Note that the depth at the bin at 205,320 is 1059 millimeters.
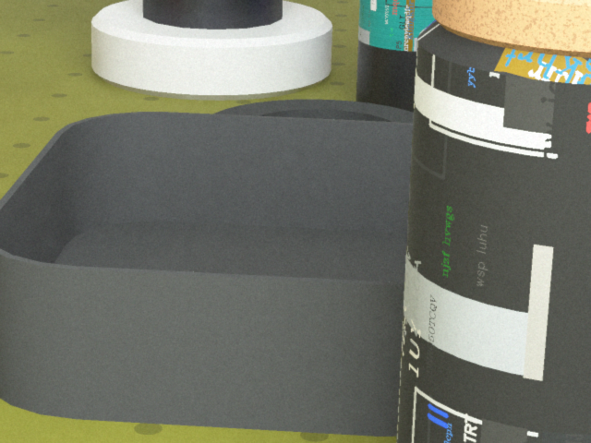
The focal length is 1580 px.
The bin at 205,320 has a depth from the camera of 1059 millimeters.
